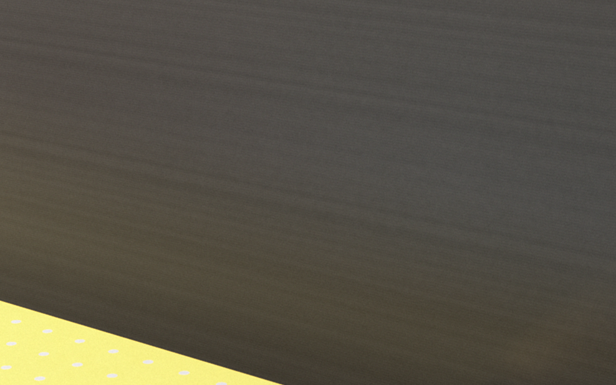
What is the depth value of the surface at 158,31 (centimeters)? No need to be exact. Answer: 46 cm
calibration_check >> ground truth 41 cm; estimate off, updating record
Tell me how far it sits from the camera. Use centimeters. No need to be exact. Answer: 41 cm
